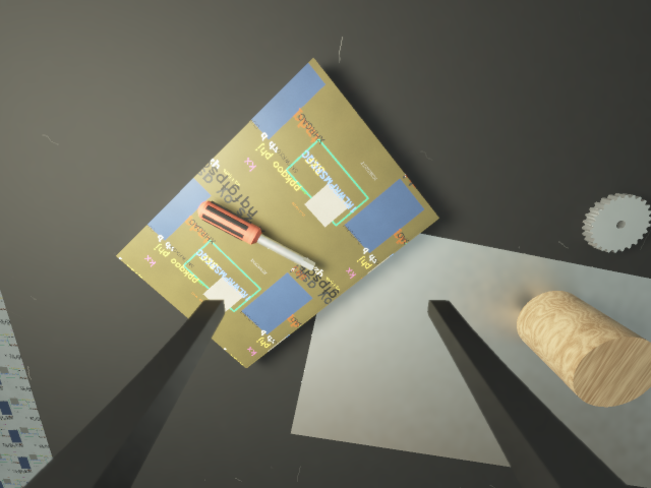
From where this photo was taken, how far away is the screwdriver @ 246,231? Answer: The z-distance from the camera to the screwdriver @ 246,231 is 224 mm.
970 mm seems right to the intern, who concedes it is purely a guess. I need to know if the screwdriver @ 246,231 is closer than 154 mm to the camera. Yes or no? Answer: no
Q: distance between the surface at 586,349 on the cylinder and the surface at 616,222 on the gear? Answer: As the crow flies, the surface at 586,349 on the cylinder to the surface at 616,222 on the gear is 106 mm.
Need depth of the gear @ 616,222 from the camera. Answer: The camera is separated from the gear @ 616,222 by 245 mm.
